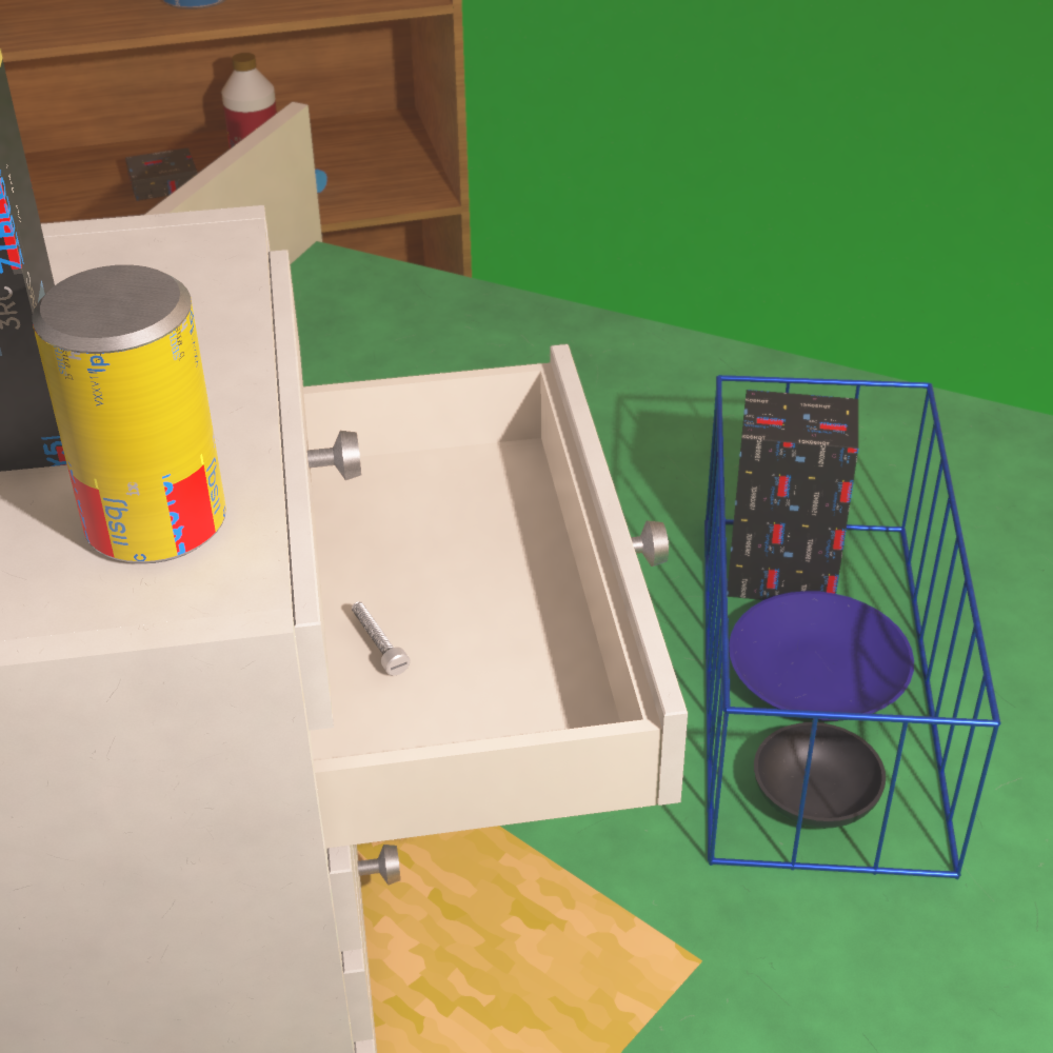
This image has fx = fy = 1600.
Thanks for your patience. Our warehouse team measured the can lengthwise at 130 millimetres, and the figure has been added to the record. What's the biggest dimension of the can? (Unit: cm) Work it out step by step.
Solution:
True size = 13.0 cm (given)
There's nothing to calculate: the length is 13.0 cm.
